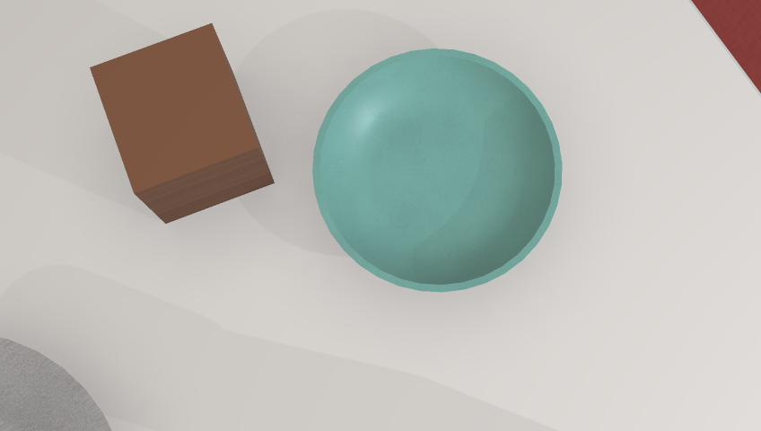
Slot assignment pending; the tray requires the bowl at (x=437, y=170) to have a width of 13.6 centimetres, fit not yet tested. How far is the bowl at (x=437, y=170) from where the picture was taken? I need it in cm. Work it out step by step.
Actual span ≈ 10.1 cm
Endpoints: (312, 170), (561, 170)
Span in pixels = 561 - 312 = 249 px
Focal length ≈ 1170 px
Depth = focal length * actual span / span in pixels = 1170 * 10.1 / 249 = 47.5 cm
